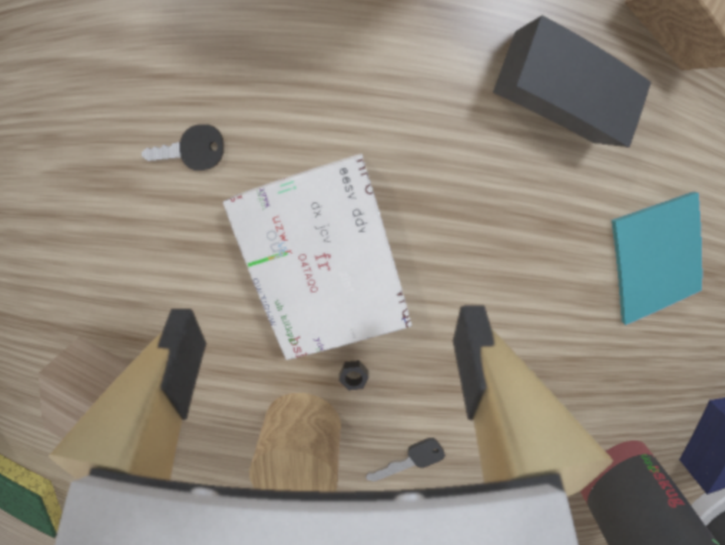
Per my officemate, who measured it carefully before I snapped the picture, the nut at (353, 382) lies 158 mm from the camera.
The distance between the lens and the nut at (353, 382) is 158 mm.
